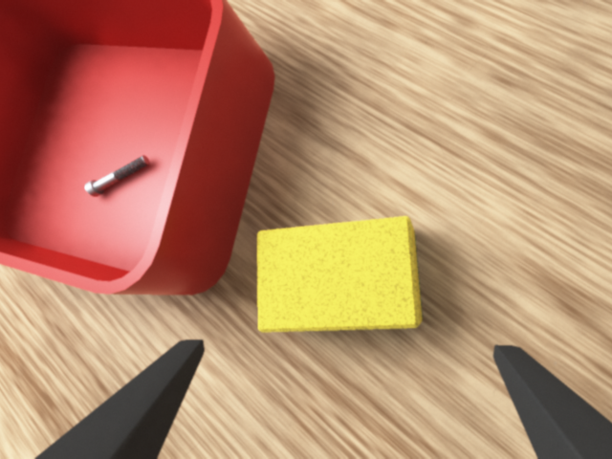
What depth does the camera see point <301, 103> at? The distance from the camera to point <301, 103> is 27.3 centimetres.
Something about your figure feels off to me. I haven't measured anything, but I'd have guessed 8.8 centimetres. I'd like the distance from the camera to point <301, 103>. Seen from the camera, point <301, 103> lies at a depth of 27.3 centimetres.
